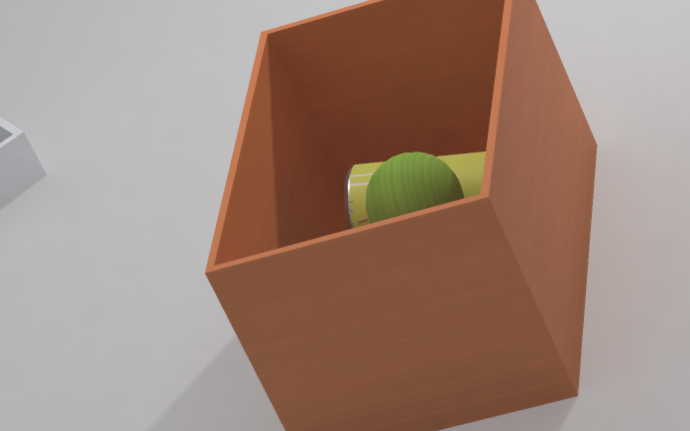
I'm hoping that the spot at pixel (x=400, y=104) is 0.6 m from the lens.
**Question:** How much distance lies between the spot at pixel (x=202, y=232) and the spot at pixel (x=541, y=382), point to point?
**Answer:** ~0.4 m

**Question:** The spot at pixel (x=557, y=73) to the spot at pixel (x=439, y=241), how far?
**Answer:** ~0.3 m

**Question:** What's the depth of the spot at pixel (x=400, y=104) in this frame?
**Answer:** ~2.5 m

